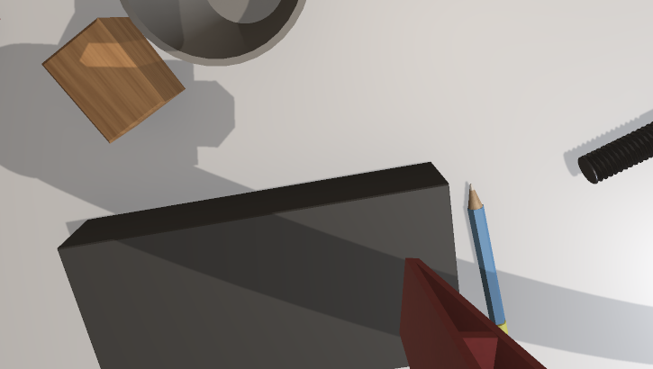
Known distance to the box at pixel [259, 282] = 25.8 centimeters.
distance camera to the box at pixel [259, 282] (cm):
25.8
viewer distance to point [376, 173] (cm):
27.7
